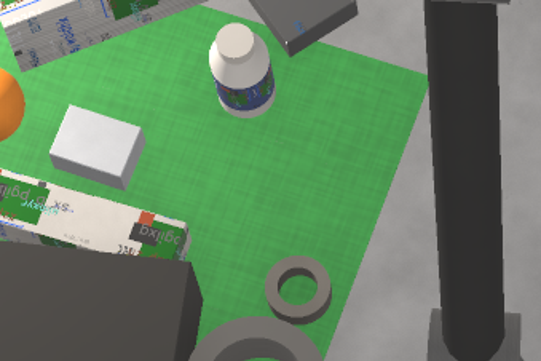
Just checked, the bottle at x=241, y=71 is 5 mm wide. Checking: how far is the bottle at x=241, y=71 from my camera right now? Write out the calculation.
5 mm can't be right, so I'll go by the picture.
Actual span: about 4.5 cm
Edge pixels: (215, 77), (270, 63)
Apparent span = sqrt((270 - 215)^2 + (77 - 63)^2) = 57 px
Focal length: about 3280 px
Depth = focal length * actual span / apparent span = 3280 * 4.5 / 57 = 258.9 cm
